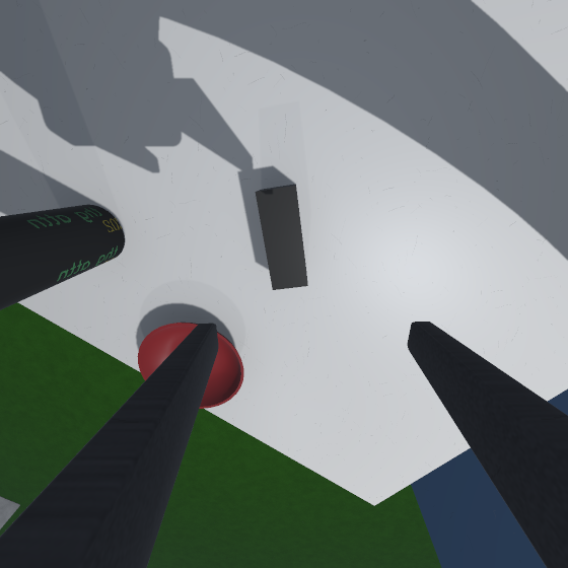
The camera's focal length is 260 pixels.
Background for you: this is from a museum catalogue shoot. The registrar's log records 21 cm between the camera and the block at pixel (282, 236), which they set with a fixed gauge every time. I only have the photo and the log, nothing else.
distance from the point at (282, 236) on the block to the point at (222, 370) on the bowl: 18.6 cm
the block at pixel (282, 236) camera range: 21 cm
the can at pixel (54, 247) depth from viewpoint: 18 cm
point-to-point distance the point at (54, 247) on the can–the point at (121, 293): 11 cm
